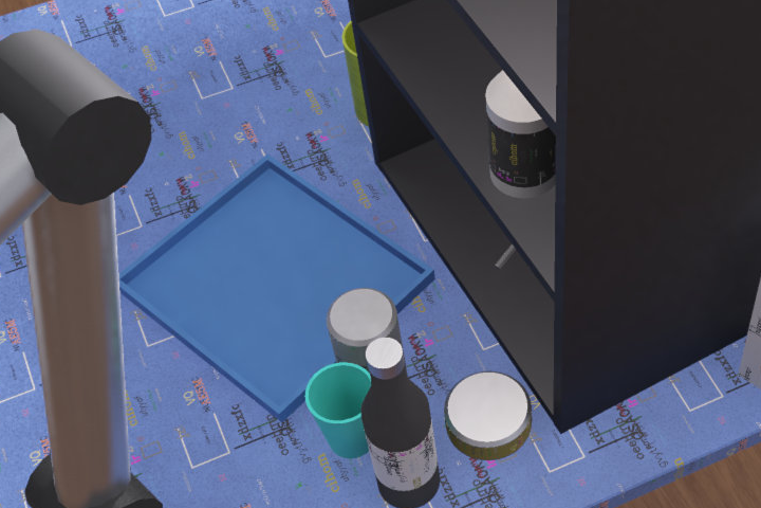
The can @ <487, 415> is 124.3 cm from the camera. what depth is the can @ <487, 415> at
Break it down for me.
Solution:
Distance from the camera ≈ 124.3 cm, as given
No estimate is needed, so the answer is 124.3 cm.
